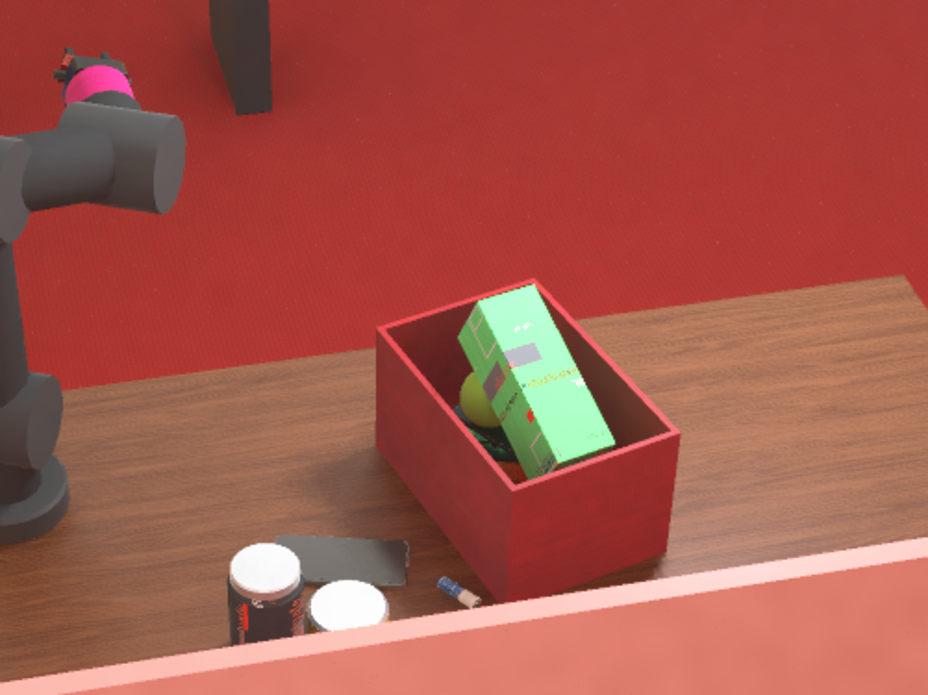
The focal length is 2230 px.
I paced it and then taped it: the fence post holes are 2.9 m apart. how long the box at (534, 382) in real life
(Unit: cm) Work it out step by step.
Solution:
Distance ~ 229.9 cm
Endpoints: (491, 299), (573, 463)
Span in pixels = sqrt((573 - 491)**2 + (463 - 299)**2) = 183 px
True span = distance * span in pixels / focal length = 229.9 * 183 / 2230 = 18.9 cm
